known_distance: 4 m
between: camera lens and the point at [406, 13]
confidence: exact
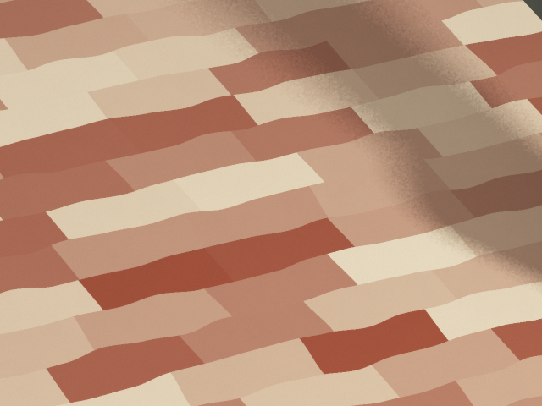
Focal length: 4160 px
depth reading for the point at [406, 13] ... 4 m
